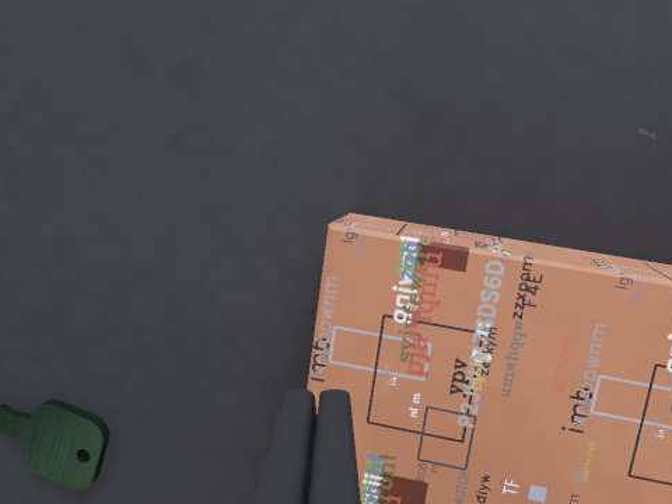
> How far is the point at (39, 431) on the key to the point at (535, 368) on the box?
around 132 mm
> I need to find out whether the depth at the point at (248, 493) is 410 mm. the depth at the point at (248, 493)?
around 159 mm
